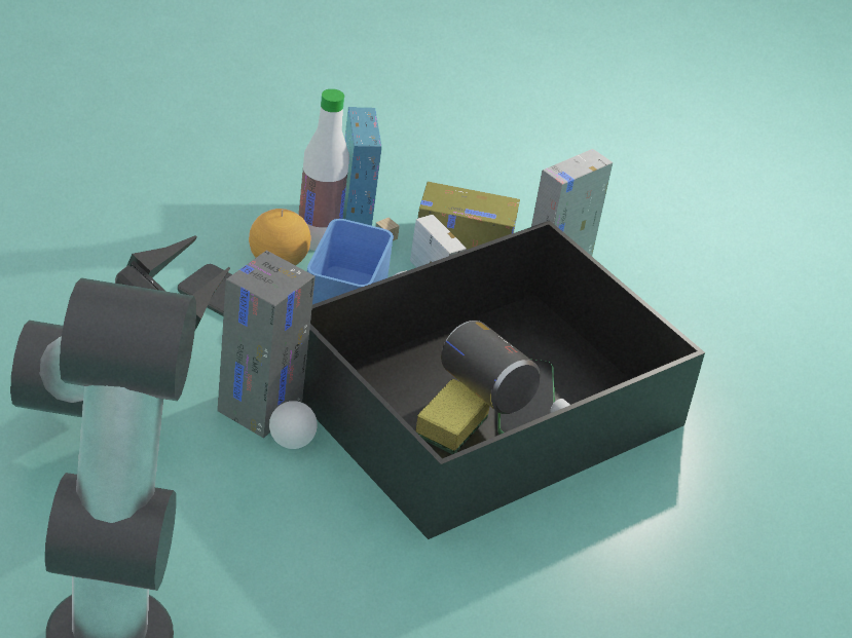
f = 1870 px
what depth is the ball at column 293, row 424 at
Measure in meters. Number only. 2.2
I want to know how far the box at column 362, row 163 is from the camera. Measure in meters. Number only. 2.47
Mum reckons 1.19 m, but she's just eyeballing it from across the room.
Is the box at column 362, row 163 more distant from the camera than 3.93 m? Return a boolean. false
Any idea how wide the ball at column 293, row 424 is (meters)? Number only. 0.05
